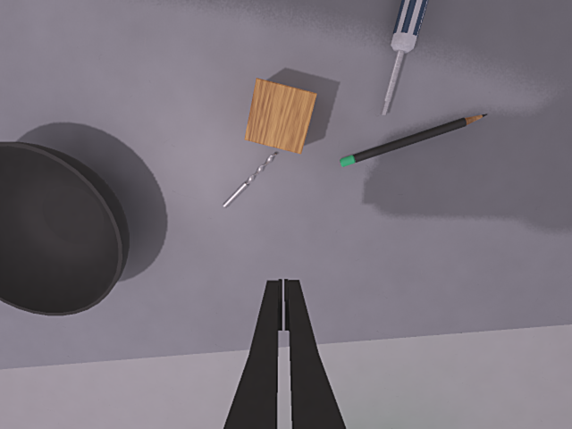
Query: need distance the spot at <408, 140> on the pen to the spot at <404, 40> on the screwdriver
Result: Roughly 7.1 centimetres
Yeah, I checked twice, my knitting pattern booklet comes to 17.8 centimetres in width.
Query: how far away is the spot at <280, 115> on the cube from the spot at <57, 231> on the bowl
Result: Roughly 24 centimetres
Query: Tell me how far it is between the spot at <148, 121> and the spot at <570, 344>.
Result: Roughly 150.4 centimetres
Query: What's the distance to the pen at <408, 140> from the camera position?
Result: Roughly 24.9 centimetres
